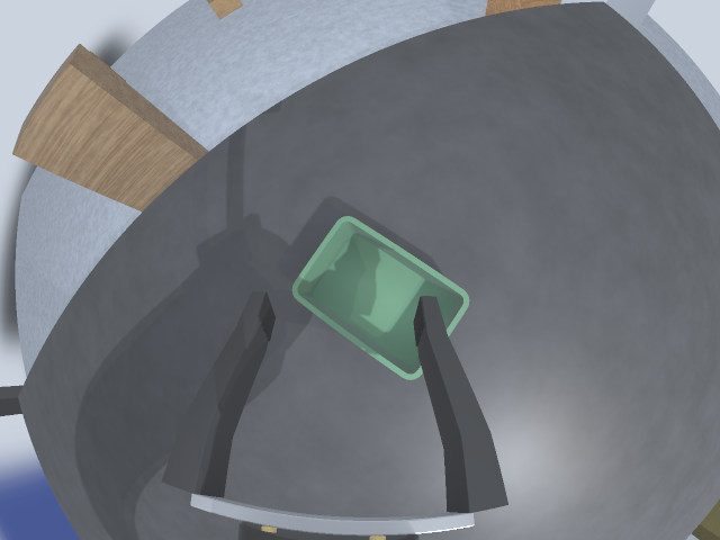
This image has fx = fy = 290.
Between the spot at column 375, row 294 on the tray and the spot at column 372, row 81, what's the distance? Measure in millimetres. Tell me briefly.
Around 229 mm.
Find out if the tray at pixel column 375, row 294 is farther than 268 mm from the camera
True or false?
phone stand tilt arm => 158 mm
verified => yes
false
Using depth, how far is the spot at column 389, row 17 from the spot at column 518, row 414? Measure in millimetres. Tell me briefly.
Looks like 2194 mm.
